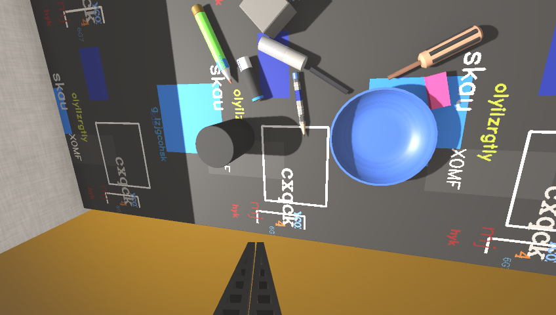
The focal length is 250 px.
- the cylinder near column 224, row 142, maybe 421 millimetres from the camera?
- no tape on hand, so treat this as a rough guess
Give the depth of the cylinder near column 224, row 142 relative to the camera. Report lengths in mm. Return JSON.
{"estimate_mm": 348}
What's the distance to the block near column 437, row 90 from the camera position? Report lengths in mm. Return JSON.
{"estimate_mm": 320}
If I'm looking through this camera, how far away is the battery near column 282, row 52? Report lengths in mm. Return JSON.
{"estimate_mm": 352}
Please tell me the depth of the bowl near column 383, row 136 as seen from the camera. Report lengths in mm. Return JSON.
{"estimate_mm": 361}
